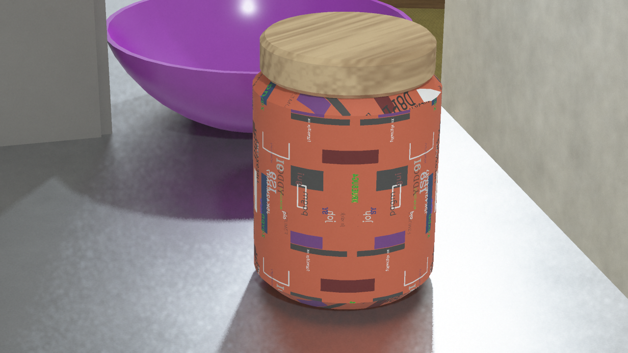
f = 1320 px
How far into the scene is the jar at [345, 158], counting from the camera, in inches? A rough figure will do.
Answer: 19
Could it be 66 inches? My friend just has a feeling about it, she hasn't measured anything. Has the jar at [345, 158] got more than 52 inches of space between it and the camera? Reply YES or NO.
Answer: NO
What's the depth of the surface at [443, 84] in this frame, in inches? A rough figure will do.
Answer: 59
